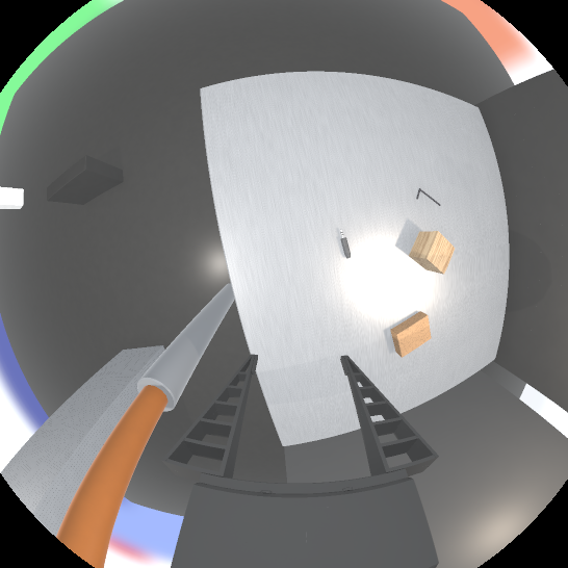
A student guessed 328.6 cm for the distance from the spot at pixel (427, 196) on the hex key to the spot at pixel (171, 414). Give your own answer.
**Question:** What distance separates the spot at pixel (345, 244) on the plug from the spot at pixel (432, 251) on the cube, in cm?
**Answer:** 14.1

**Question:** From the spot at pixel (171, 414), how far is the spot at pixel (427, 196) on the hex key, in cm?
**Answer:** 208.1

